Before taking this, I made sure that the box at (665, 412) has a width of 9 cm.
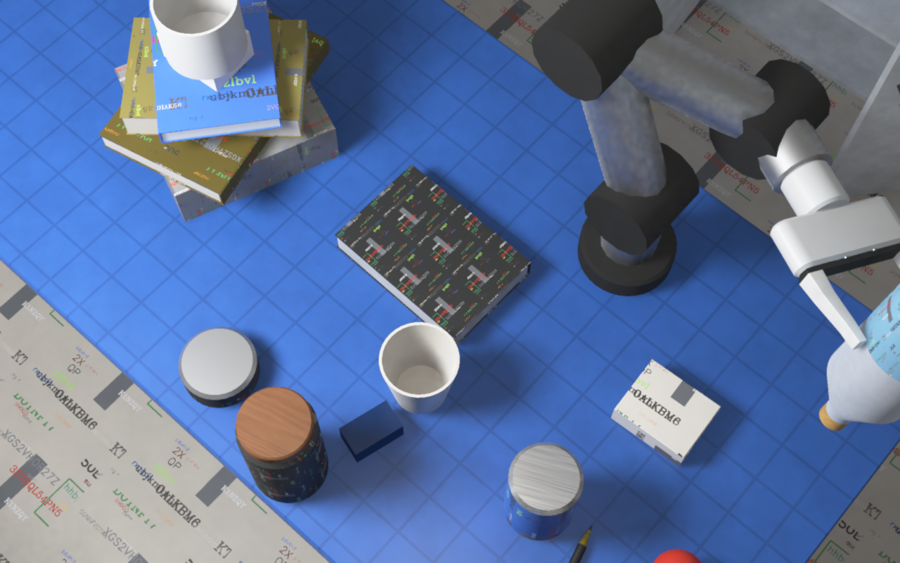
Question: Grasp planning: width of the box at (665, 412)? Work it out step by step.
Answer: True size = 9.0 cm (from the question)
Answer: 9.0 cm
